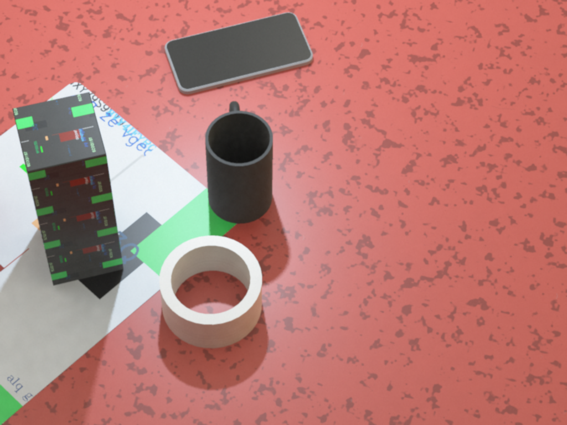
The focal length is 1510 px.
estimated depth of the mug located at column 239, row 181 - 4.8 ft
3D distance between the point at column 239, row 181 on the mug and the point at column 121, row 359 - 0.7 ft
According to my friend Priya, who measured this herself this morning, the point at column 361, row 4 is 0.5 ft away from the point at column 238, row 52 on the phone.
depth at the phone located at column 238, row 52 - 5.2 ft
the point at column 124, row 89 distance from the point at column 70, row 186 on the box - 0.9 ft
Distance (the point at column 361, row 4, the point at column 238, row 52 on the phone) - 0.5 ft
